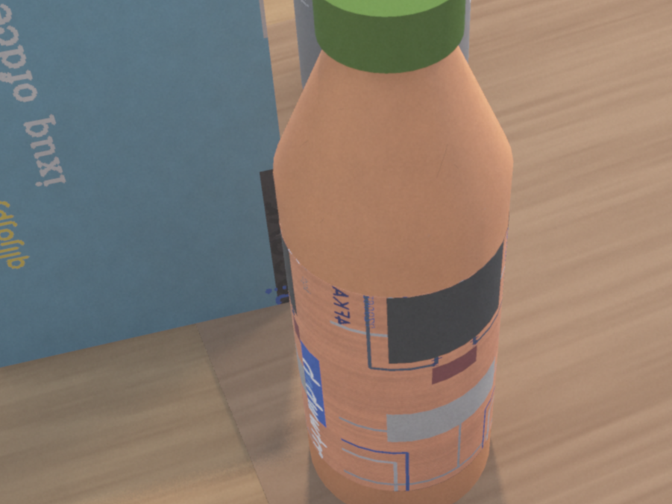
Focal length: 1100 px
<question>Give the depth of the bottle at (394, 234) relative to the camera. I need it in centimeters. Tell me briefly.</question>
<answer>Depth: 22.7 cm.</answer>
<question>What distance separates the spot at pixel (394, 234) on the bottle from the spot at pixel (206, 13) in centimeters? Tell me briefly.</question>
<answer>Looks like 8.9 cm.</answer>
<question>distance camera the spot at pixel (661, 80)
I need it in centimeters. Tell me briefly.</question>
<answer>Maybe 43.5 cm.</answer>
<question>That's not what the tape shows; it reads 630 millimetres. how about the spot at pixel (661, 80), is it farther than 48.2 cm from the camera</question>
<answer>Yes.</answer>
